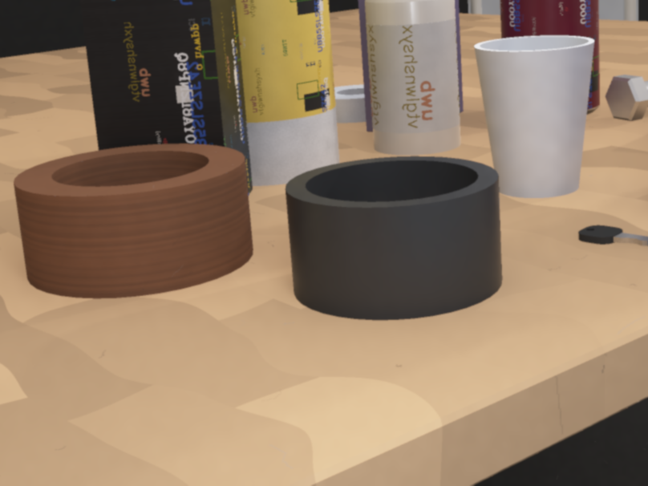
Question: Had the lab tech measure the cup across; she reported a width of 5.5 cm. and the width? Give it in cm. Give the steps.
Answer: Real size ≈ 5.5 cm (your figure)
No estimate is needed, so the answer is 5.5 cm.
